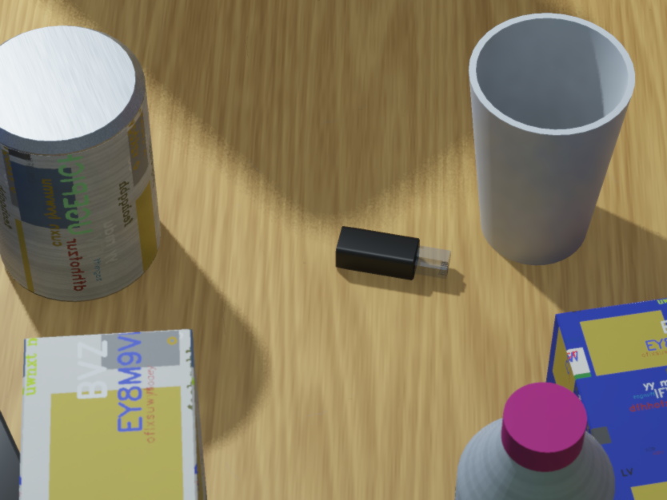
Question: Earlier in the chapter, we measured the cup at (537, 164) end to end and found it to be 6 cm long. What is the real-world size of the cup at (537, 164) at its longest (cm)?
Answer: 6

